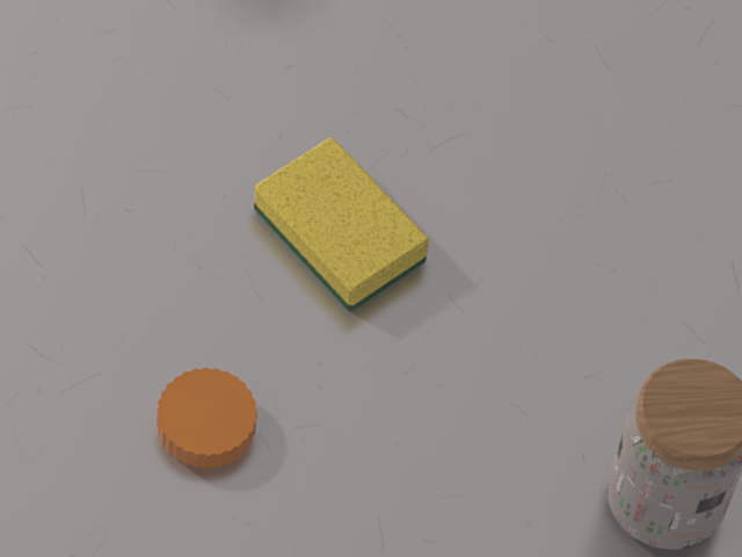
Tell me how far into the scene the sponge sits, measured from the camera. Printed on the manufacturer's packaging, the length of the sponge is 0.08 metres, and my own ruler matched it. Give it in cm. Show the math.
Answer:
True span: about 8.0 cm (your figure)
Opposite edges: (287, 164), (394, 281)
Span in pixels = sqrt((394 - 287)^2 + (281 - 164)^2) = 159 px
Focal length: about 2940 px
Depth = focal length * true span / span in pixels = 2940 * 8.0 / 159 = 147.9 cm
